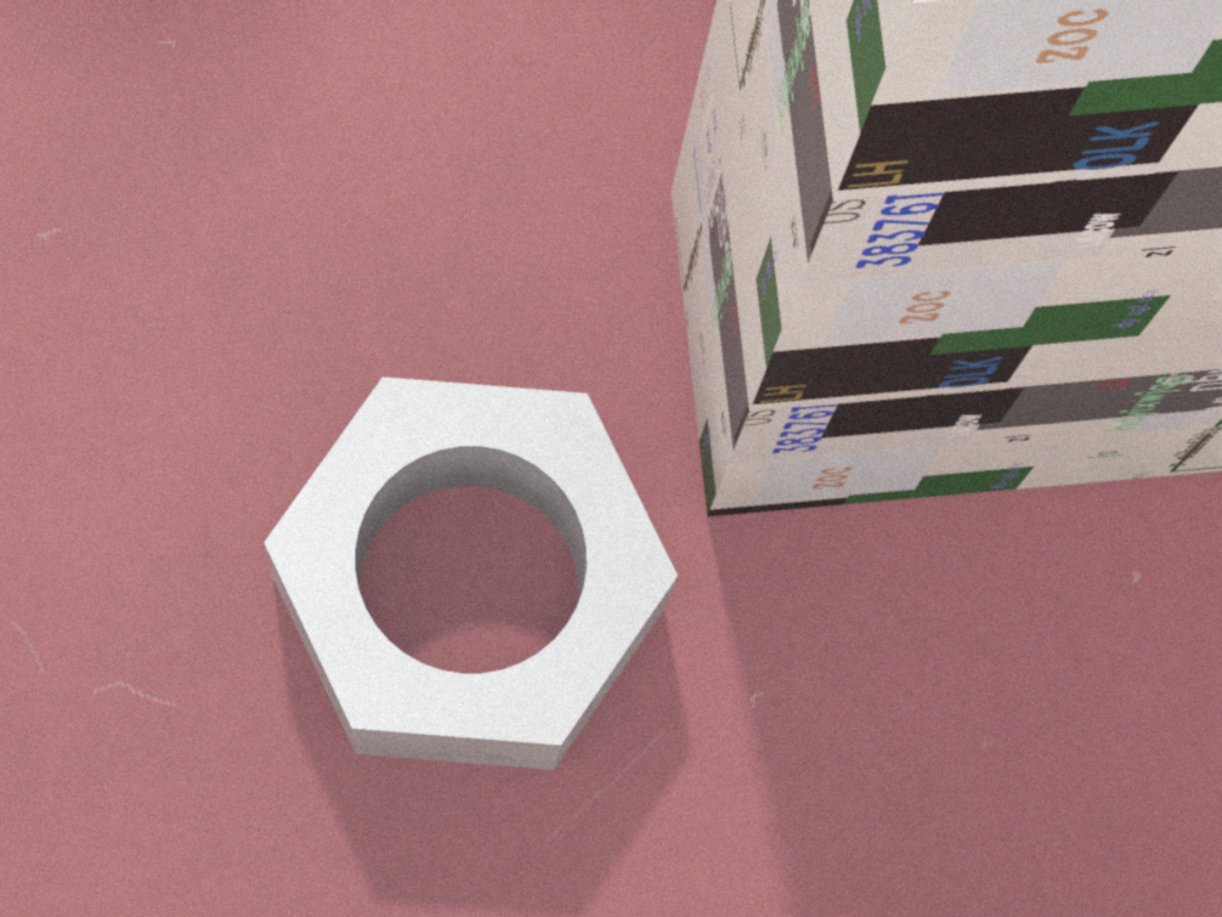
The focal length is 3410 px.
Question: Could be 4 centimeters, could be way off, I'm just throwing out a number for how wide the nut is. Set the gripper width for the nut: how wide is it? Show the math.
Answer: Distance ≈ 36.5 cm
Endpoints: (269, 557), (671, 589)
Span in pixels = √((671 - 269)² + (589 - 557)²) = 403 px
Physical span = distance · span in pixels / focal length = 36.5 · 403 / 3410 = 4.3 cm
